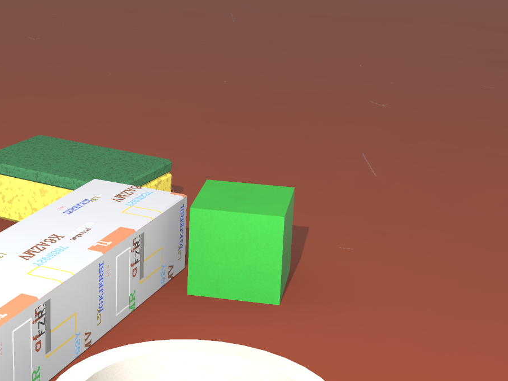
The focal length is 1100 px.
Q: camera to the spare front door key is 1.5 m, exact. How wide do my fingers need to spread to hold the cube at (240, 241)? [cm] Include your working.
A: Depth ~ 47.3 cm
Edge pixels: (189, 237), (290, 246)
Span in the image = sqrt((290 - 189)**2 + (246 - 237)**2) = 101 px
Physical span = depth * span in the image / focal length = 47.3 * 101 / 1100 = 4.3 cm
